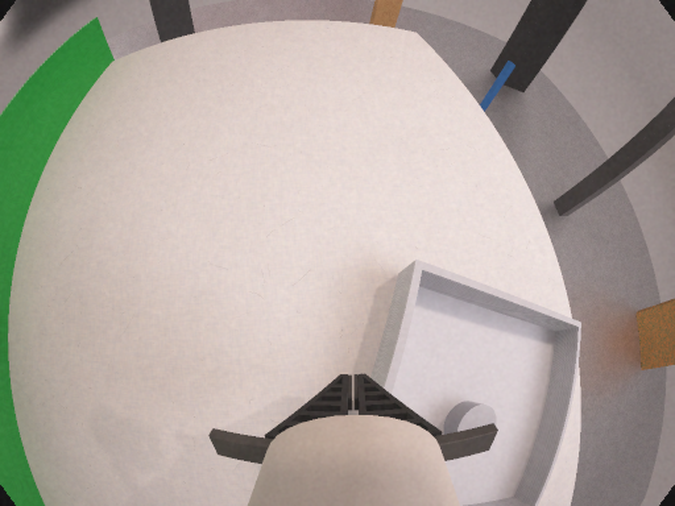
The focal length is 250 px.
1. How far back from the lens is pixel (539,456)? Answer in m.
0.155 m.
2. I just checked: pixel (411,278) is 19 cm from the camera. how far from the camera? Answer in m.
0.19 m.
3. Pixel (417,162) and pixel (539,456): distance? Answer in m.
0.394 m.
